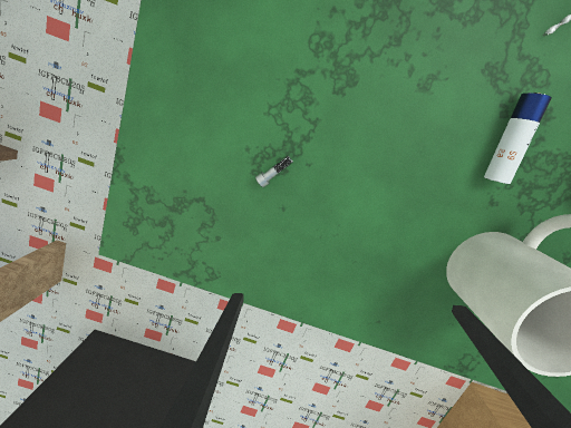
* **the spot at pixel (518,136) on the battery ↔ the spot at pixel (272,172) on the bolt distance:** 185 millimetres.
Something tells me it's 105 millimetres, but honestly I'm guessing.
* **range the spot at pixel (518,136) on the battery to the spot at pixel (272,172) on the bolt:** 185 millimetres.
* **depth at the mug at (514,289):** 192 millimetres.
